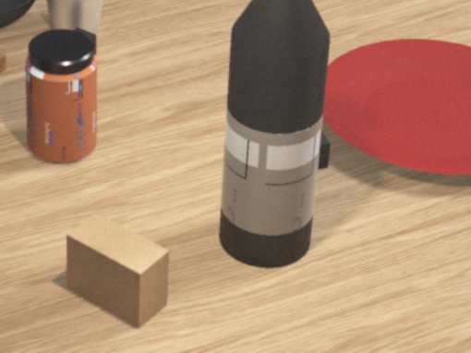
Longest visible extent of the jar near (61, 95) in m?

0.14

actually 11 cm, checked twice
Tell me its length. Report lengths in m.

0.11

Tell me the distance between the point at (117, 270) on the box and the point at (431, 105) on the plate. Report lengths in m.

0.39

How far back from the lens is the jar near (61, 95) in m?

1.27

